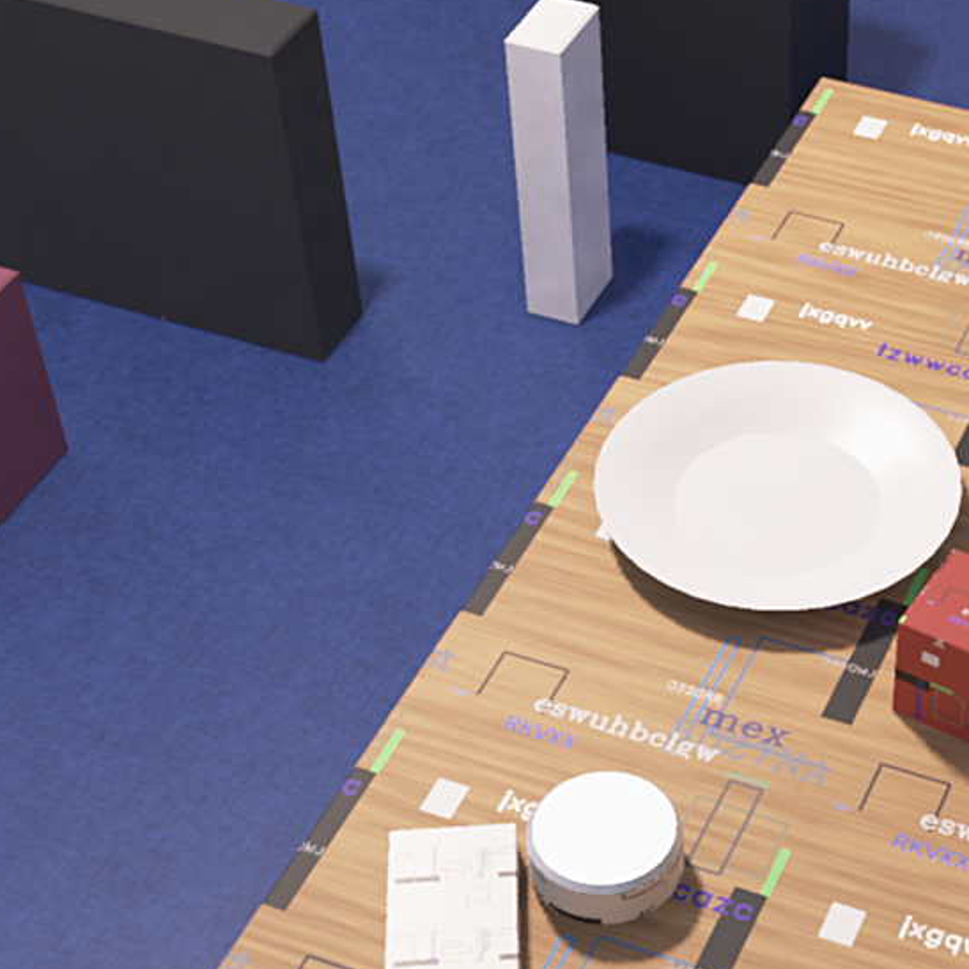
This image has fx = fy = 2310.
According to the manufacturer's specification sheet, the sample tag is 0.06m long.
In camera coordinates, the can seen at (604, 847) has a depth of 1.24m.
